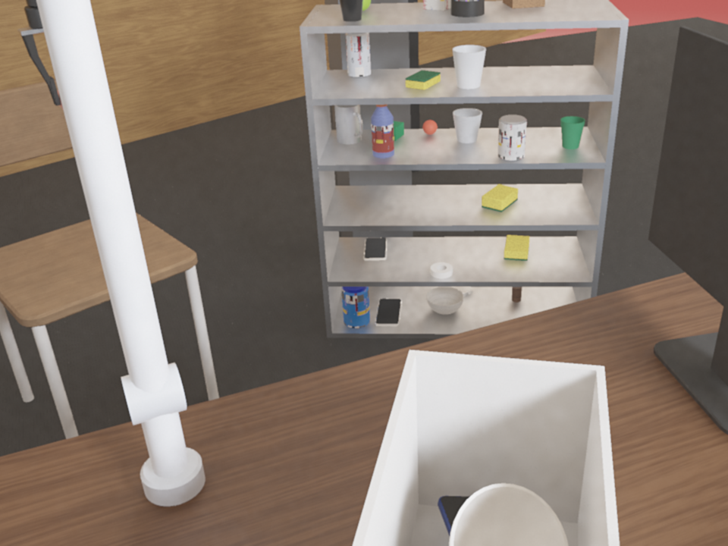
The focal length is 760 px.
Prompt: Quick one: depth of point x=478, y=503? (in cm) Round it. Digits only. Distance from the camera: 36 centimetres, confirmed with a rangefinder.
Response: 36

